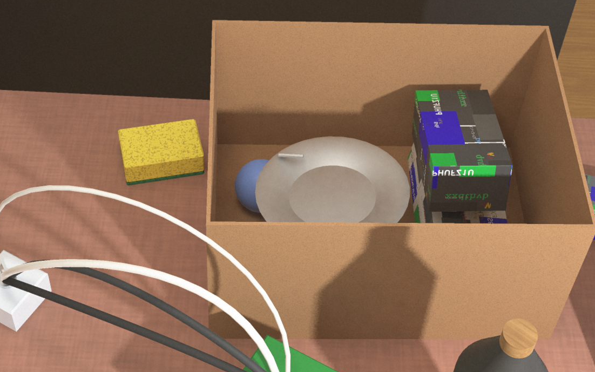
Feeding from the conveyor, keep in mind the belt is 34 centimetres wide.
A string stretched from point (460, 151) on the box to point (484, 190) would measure 5 centimetres.
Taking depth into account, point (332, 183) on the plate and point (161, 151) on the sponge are 23 centimetres apart.
